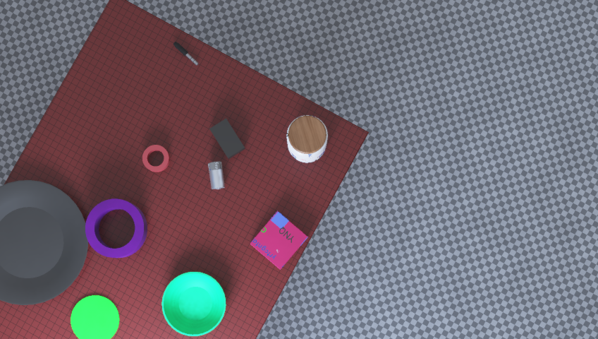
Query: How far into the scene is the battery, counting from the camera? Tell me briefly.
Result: I'd estimate 2.19 m.
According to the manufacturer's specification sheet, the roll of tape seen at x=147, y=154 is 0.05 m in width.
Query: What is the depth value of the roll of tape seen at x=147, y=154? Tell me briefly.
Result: Depth: 2.15 m.
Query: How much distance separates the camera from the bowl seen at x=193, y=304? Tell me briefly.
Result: 2.14 m.
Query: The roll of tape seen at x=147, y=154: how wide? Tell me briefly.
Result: No need to estimate: it's 0.05 m.
